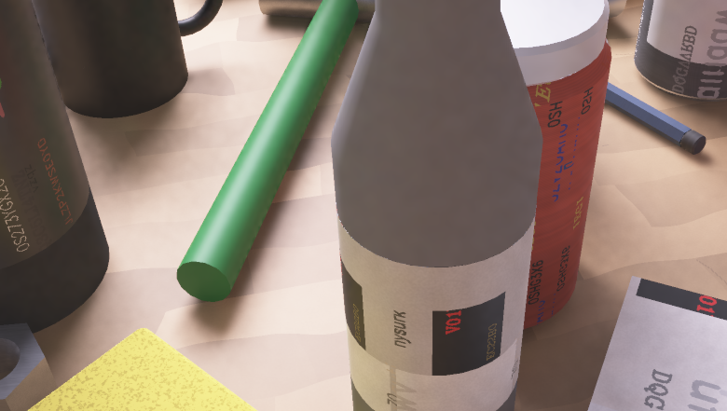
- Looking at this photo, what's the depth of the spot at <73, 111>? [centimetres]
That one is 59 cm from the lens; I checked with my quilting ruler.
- 59 cm.
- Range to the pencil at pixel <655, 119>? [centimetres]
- 53.7 cm.
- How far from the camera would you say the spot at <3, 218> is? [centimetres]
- 39.6 cm.
